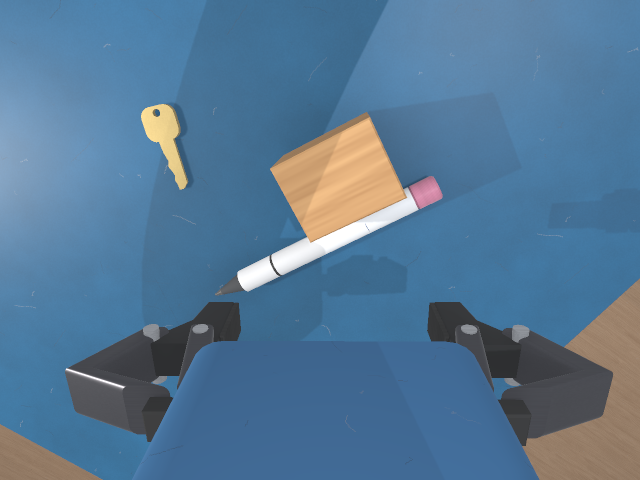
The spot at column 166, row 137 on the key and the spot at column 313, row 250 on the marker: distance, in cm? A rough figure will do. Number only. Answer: 10
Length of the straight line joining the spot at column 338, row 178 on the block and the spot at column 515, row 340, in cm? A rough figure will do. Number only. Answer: 10
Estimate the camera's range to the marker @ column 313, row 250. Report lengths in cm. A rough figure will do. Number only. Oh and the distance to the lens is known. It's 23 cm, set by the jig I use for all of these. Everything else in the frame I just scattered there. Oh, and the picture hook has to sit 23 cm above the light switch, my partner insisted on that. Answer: 23
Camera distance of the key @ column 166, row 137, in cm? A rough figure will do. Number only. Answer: 23
